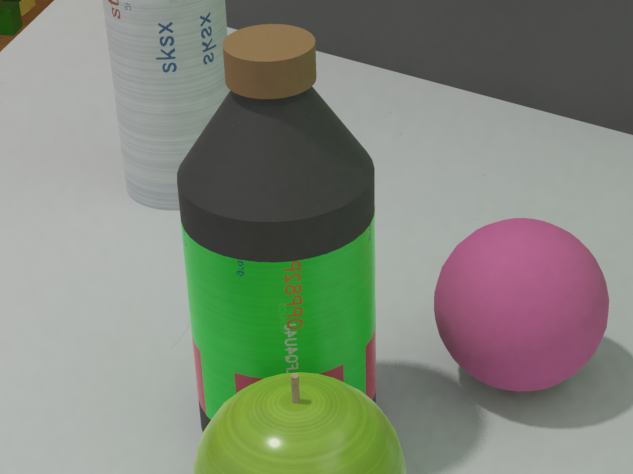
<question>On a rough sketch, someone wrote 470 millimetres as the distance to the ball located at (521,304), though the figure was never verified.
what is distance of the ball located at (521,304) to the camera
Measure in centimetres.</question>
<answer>47.1 cm</answer>
